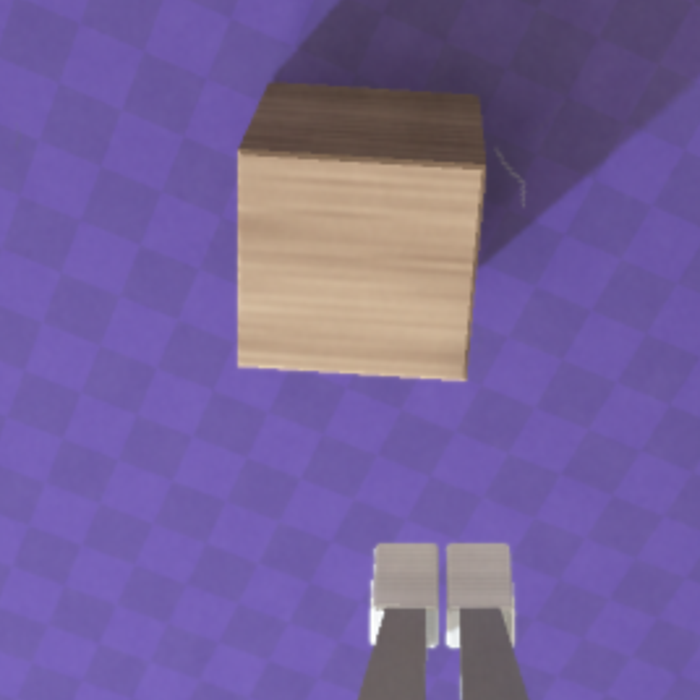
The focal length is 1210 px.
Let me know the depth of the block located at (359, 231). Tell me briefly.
Approximately 17 centimetres.
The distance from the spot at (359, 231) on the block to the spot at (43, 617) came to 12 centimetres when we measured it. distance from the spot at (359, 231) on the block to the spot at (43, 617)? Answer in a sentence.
You said it's 12 centimetres.
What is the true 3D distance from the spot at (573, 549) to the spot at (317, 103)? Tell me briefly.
10 centimetres
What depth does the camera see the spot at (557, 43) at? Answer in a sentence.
That's 18 centimetres.
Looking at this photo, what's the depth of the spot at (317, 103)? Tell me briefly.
Depth: 18 centimetres.
